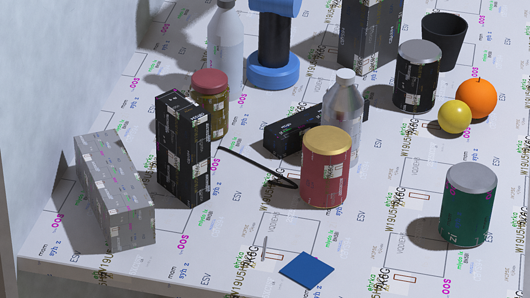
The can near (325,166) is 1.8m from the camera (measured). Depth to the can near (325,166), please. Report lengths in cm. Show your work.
Depth = 180.0 cm (from the question)
So the depth is 180.0 cm.
